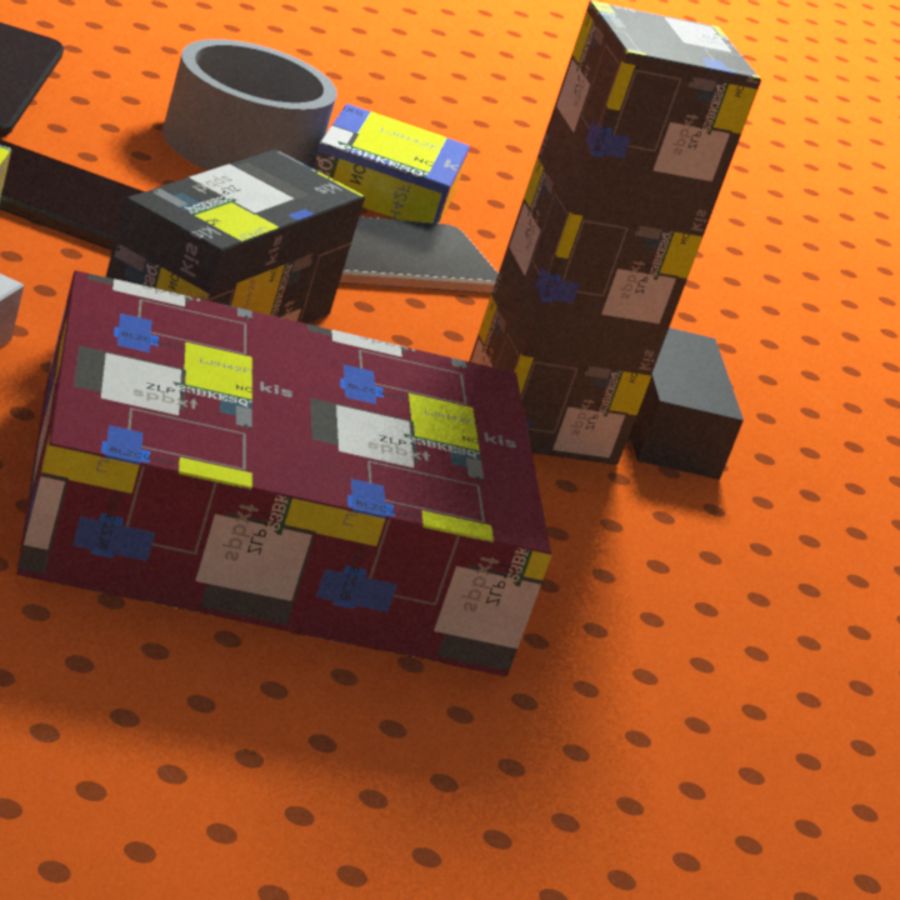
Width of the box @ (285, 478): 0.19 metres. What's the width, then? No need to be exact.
0.19 metres.
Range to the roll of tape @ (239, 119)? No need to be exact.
1.26 metres.
